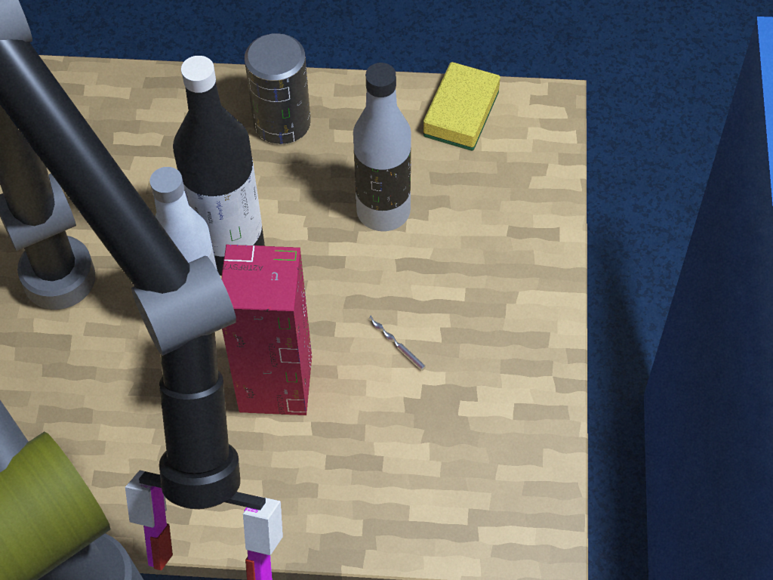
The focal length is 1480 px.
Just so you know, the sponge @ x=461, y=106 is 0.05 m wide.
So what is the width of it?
The answer is 0.05 m.
